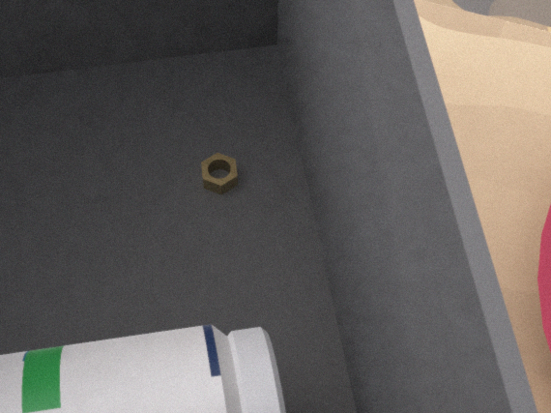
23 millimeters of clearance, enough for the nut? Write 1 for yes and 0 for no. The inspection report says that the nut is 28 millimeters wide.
0
